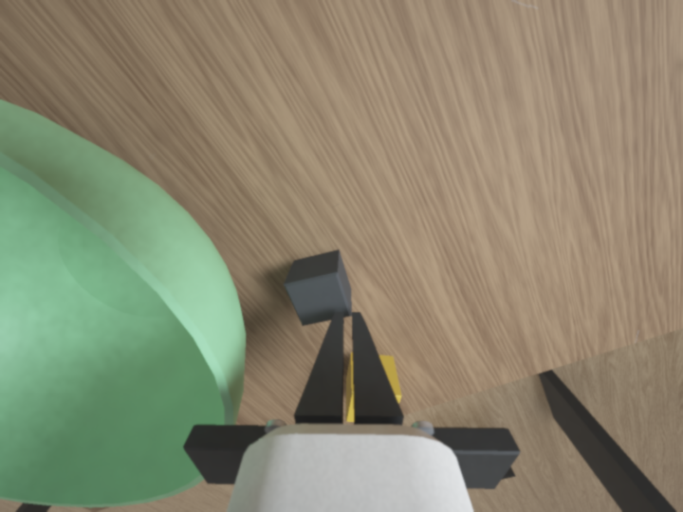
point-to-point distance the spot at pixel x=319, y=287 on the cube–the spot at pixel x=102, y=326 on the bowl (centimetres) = 15
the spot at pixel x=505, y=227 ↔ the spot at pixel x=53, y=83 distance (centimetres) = 22
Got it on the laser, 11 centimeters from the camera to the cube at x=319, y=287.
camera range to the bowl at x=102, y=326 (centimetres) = 14.7
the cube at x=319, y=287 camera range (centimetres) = 11
